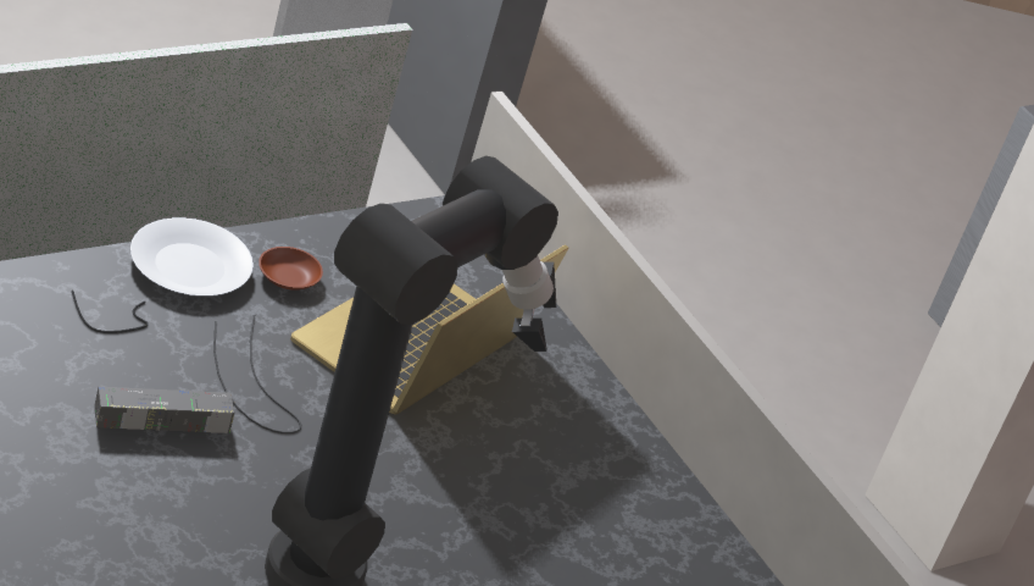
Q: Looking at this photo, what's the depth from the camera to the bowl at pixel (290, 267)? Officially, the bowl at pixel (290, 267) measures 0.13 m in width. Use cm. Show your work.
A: True size = 13.0 cm (given)
Opposite edges: (259, 258), (320, 278)
Apparent size = √((320 − 259)² + (278 − 258)²) = 64 px
Focal length ≈ 2470 px
Depth = focal length × true size / apparent size = 2470 × 13.0 / 64 = 501.7 cm
